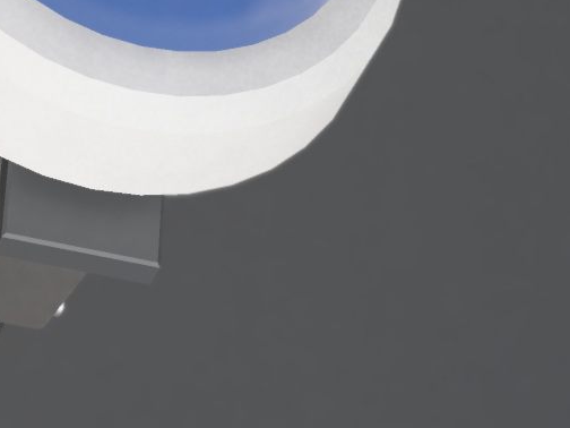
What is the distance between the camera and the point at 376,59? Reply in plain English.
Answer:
The depth of the point at 376,59 is 97.1 cm.
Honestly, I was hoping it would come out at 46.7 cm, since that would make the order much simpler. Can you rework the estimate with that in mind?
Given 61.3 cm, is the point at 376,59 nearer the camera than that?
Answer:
nope
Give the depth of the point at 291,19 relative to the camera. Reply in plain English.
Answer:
The point at 291,19 is at a depth of 41.3 cm.
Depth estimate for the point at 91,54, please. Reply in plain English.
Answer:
The point at 91,54 is at a depth of 40.7 cm.
